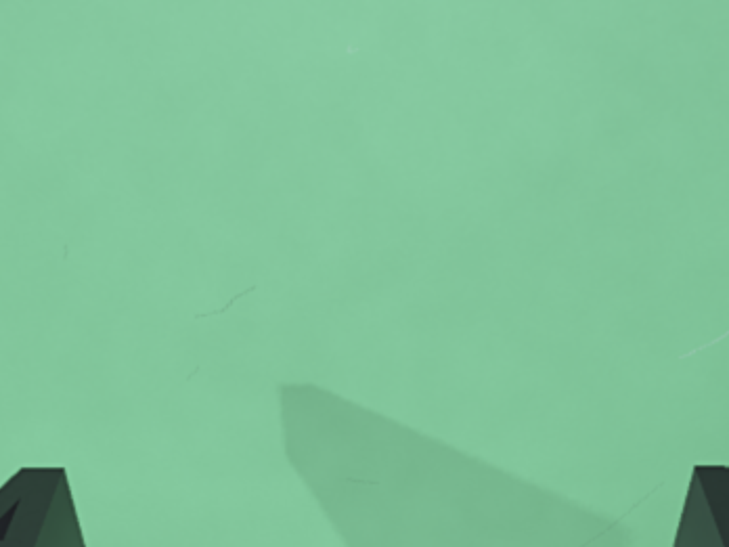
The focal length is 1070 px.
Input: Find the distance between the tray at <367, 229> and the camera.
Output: 5.3 inches or so.
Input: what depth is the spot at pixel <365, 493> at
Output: Around 6.5 inches.
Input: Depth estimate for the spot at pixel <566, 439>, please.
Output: I'd say 6.2 inches.
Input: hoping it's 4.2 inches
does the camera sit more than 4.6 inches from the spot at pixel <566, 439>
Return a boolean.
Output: true
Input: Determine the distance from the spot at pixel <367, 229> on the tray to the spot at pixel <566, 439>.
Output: Looks like 1.9 inches.
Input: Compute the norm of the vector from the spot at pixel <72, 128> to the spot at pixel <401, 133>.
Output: Straight line: 1.5 inches.
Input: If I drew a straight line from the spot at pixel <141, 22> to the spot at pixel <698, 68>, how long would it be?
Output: roughly 2.4 inches
